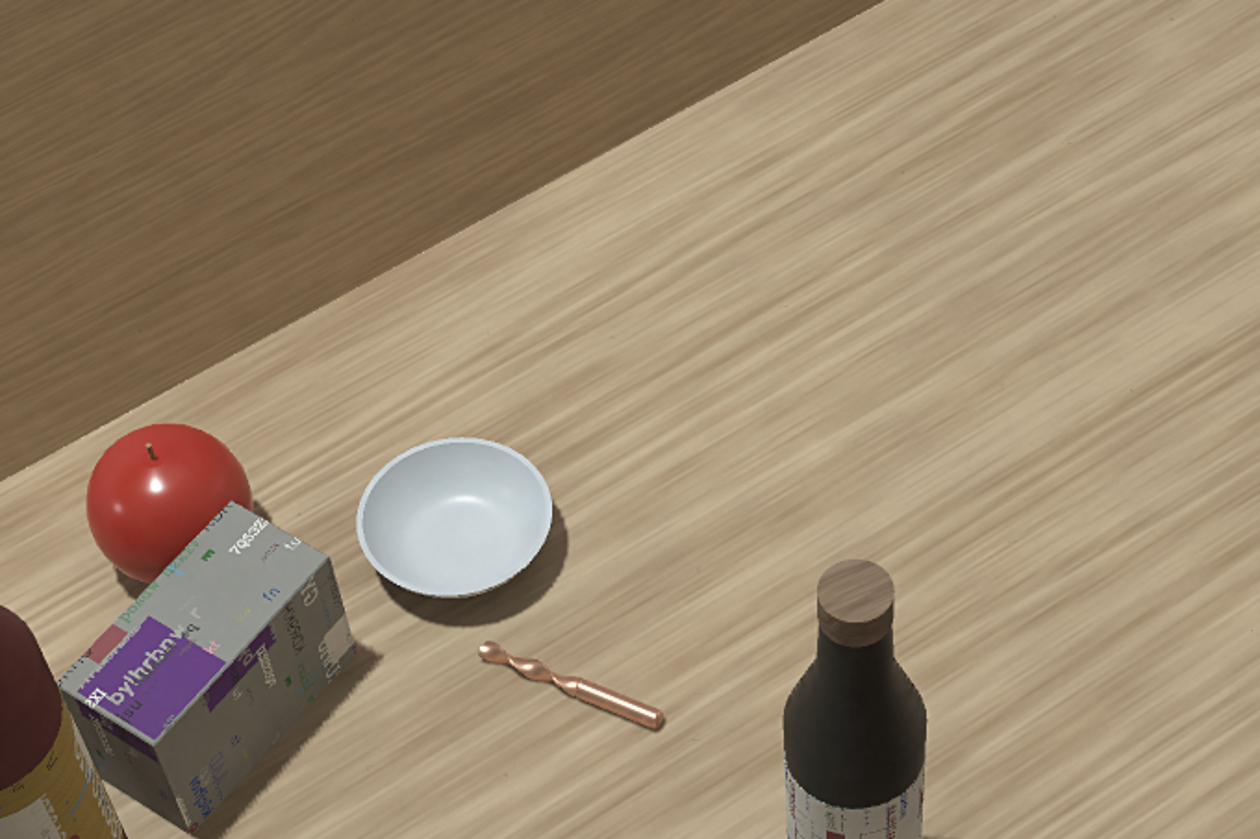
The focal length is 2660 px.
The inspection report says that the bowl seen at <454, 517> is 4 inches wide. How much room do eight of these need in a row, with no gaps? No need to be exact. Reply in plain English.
Going by the figure you gave, it's 32 inches.
